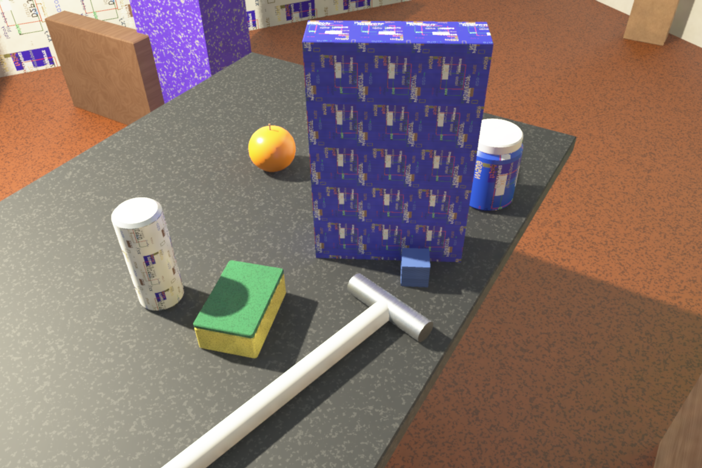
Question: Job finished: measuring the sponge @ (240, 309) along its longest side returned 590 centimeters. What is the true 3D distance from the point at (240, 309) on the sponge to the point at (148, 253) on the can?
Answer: Around 11.7 centimeters.

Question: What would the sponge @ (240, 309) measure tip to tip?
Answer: It looks closer to 11.1 centimeters, so I'd double-check that 590 centimeters.

